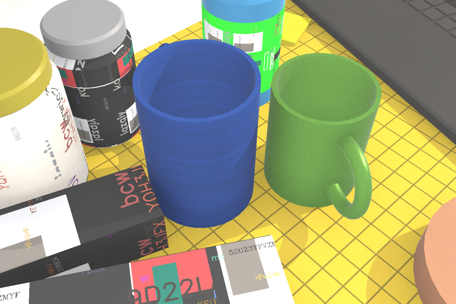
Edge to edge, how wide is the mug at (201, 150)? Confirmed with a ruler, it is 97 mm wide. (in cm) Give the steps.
True span ≈ 9.7 cm, as given
There's nothing to calculate: the width is 9.7 cm.
